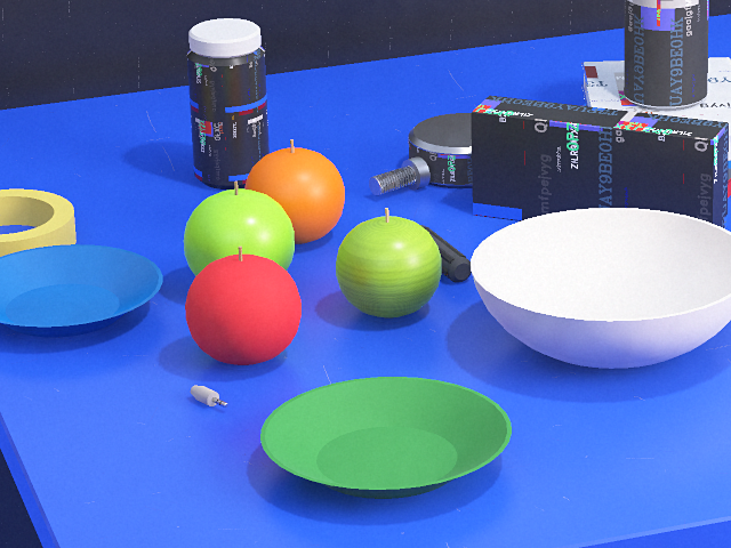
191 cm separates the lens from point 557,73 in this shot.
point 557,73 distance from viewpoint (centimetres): 191
